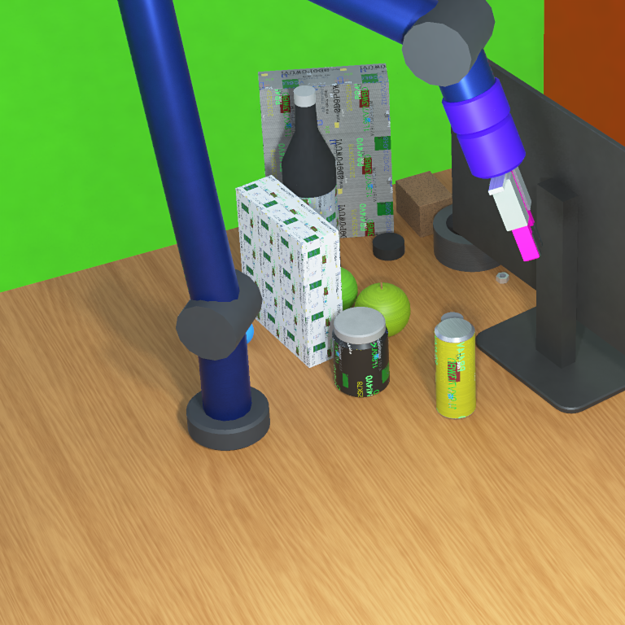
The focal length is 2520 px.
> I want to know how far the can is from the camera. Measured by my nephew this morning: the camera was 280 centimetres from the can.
280 centimetres
